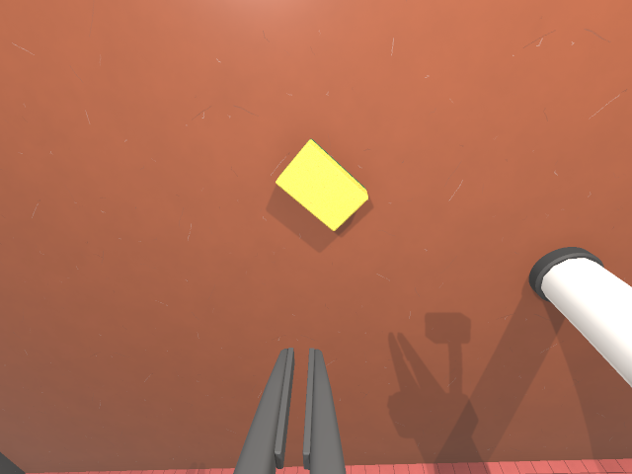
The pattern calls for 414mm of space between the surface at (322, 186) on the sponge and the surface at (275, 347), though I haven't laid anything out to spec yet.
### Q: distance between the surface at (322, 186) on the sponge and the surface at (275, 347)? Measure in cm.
34.4

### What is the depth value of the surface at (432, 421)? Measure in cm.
62.9

